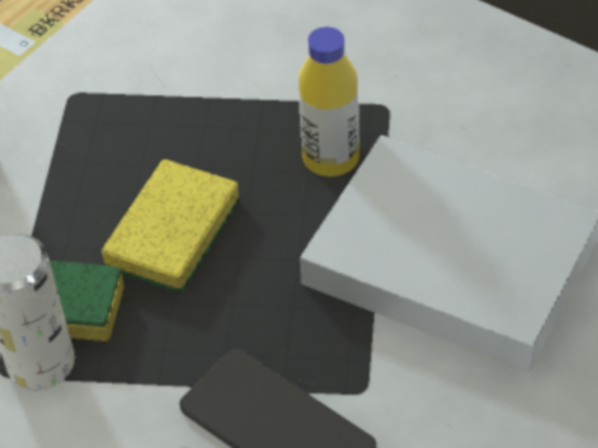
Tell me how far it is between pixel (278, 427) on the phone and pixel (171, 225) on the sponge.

0.21 meters

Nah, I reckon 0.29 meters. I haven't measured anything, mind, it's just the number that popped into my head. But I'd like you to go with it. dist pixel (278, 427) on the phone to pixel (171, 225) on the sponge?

0.21 meters

